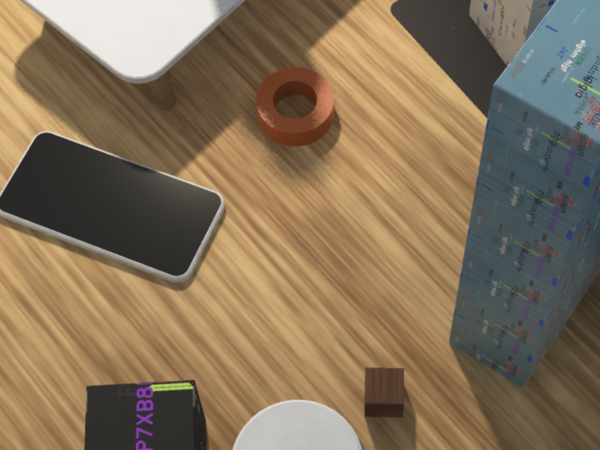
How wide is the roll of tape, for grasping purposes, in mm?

55

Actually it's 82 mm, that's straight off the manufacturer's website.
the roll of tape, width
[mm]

82

